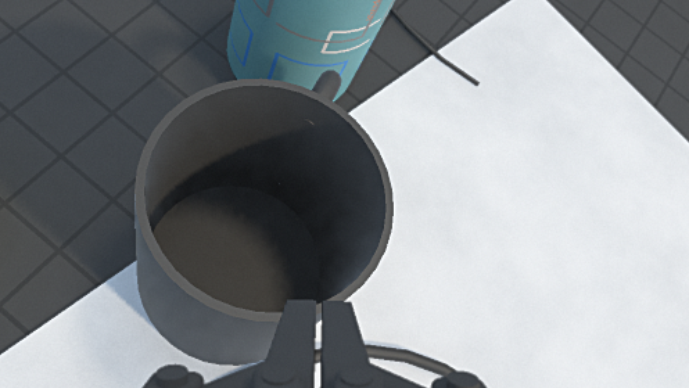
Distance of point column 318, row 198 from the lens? 0.298 metres
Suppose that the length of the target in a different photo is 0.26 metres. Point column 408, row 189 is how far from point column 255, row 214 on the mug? 0.088 metres
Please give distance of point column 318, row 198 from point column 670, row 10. 0.339 metres
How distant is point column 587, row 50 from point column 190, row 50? 0.263 metres
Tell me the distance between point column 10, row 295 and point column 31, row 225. 0.034 metres
